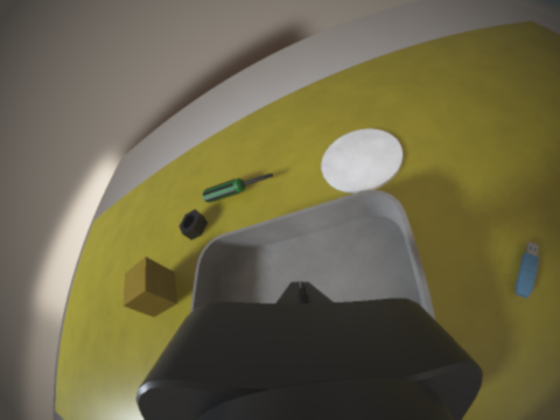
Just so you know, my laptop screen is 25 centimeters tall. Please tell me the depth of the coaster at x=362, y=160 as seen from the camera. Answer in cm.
28.1
